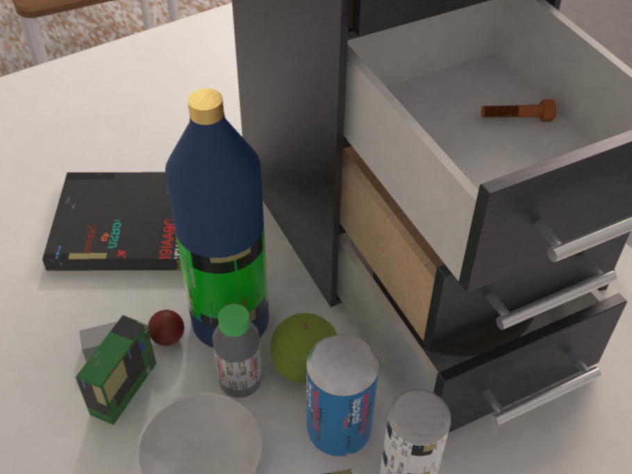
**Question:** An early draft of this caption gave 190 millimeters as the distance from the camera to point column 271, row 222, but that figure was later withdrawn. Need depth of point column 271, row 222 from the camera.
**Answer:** 1022 millimeters

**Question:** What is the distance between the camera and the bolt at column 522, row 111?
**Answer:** 762 millimeters

